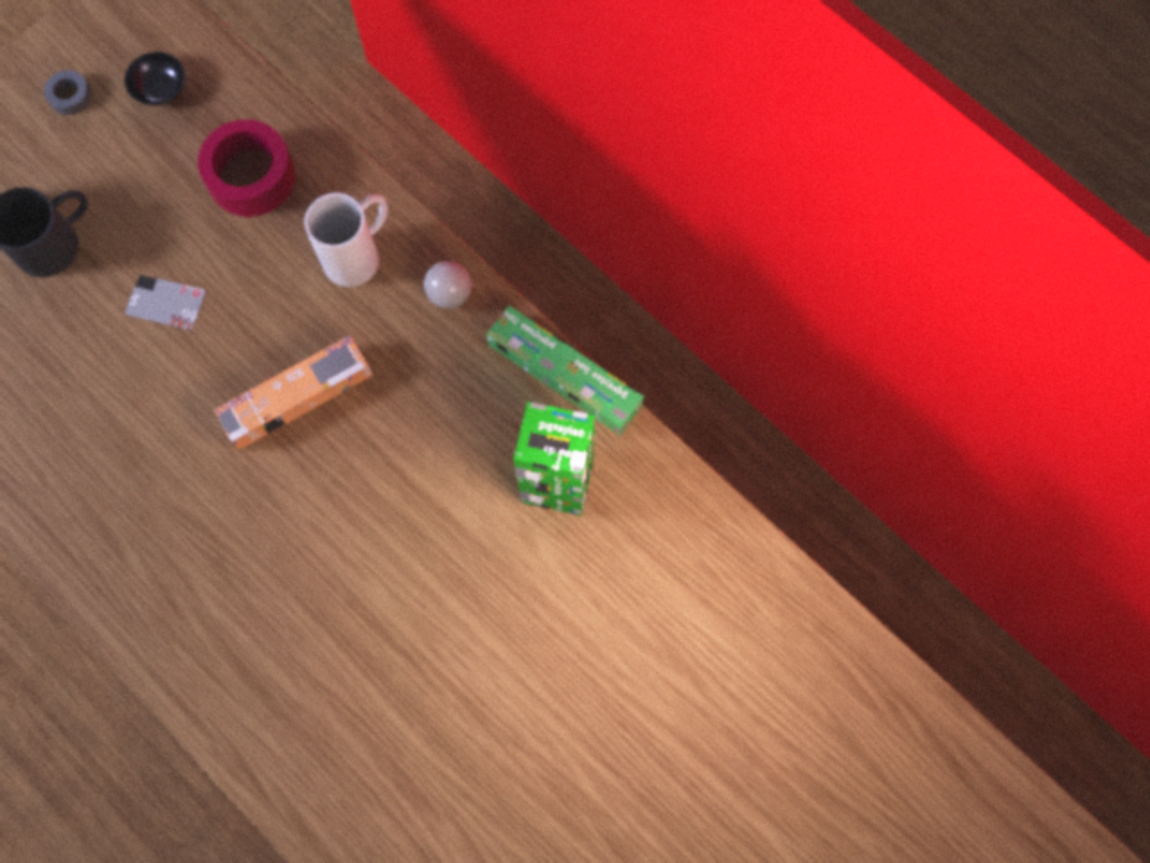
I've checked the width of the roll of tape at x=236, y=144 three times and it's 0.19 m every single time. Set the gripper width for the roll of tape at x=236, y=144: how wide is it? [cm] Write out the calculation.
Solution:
Actual span ≈ 19.0 cm, as given
No estimate is needed, so the answer is 19.0 cm.
